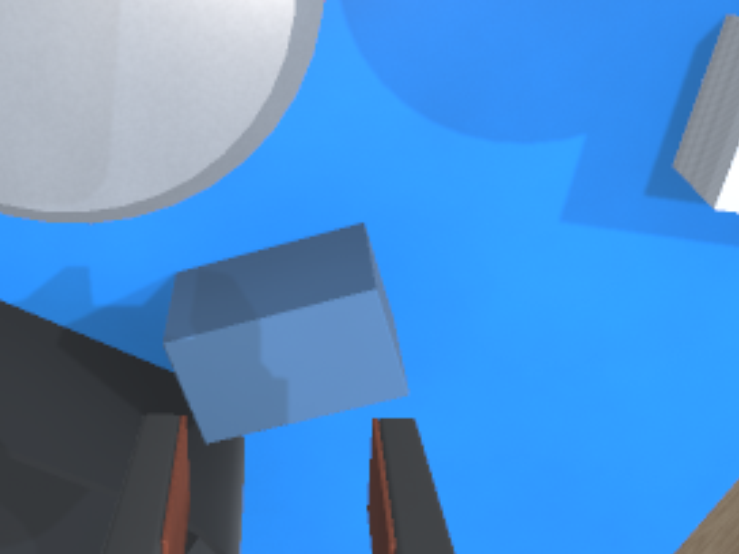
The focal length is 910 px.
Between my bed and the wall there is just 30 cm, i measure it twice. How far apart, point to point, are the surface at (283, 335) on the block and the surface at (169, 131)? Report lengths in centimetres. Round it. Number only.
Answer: 11
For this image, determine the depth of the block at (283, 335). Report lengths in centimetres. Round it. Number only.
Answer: 23
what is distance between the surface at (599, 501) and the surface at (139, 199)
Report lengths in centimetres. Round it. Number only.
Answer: 23
